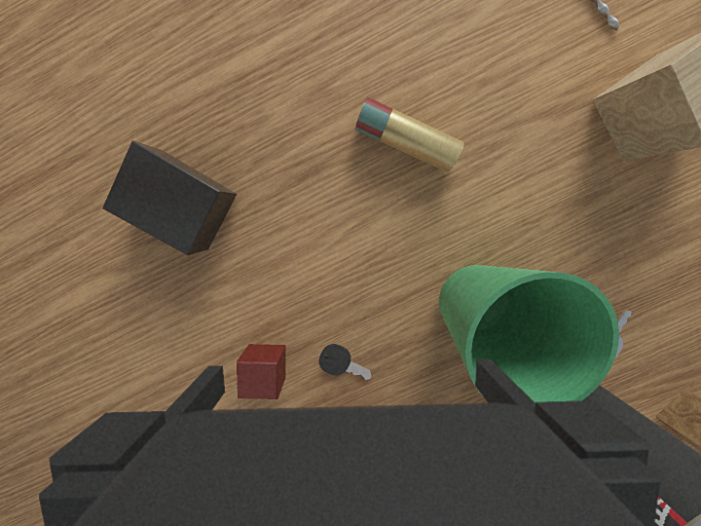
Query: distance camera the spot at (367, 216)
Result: The depth is 214 mm.
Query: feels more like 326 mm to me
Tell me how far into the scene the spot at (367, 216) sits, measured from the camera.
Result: About 214 mm.
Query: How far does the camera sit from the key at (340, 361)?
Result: Roughly 231 mm.
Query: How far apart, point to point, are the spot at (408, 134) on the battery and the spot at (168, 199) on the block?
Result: Estimated: 156 mm.
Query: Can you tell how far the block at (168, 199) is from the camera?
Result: Around 181 mm.
